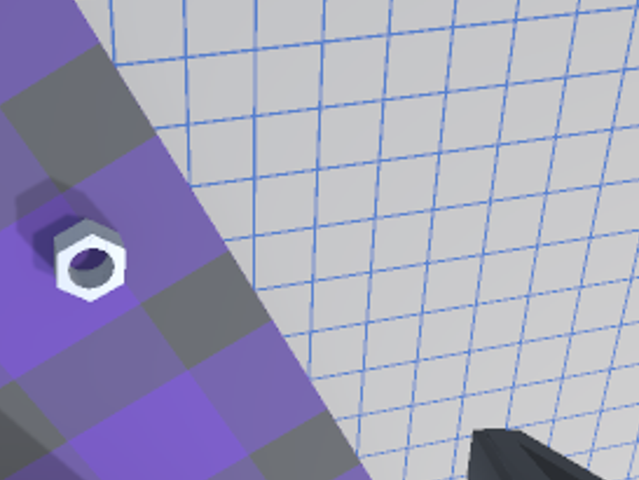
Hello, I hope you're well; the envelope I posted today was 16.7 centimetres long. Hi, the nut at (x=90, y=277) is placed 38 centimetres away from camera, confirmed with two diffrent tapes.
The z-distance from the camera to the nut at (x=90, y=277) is 38 centimetres.
